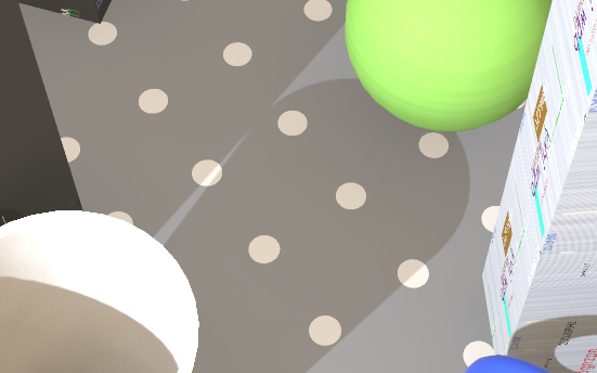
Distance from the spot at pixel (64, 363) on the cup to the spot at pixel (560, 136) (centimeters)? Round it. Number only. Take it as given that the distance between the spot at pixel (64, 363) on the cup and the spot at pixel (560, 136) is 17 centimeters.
17
